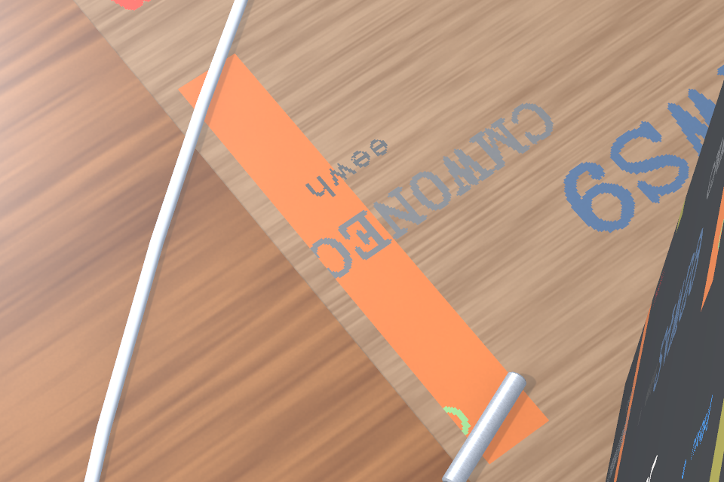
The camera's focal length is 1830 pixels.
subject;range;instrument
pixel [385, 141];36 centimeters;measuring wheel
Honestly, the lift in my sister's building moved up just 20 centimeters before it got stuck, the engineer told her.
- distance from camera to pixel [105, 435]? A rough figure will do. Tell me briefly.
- 33 centimeters.
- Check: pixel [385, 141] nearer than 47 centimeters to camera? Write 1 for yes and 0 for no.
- 1
